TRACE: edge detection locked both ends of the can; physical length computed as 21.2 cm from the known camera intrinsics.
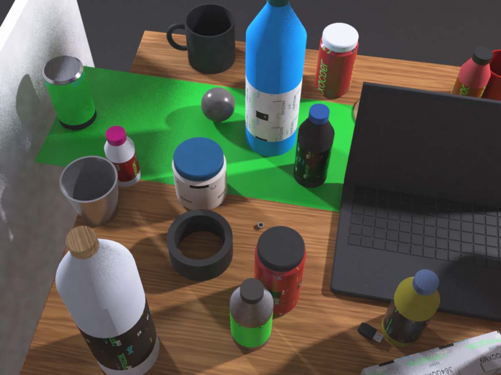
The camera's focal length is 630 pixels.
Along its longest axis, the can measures 21.2 cm.
